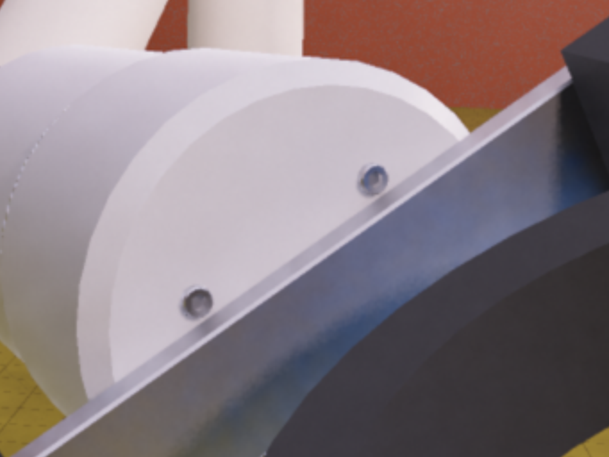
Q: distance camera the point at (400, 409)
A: 14.9 centimeters
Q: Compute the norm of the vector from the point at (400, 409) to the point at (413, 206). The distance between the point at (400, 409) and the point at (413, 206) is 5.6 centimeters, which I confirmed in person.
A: 5.6 centimeters
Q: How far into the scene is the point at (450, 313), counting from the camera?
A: 15.9 centimeters
